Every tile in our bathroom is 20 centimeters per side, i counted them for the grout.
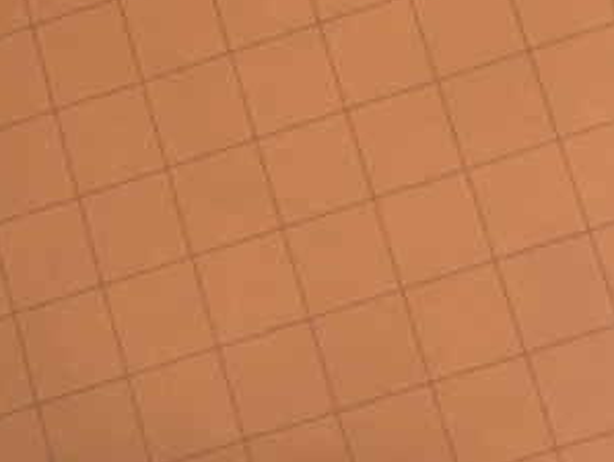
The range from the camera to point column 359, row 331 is 14.3 centimeters.
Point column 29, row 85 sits 15.8 centimeters from the camera.
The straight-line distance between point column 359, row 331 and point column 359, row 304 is 0.4 centimeters.
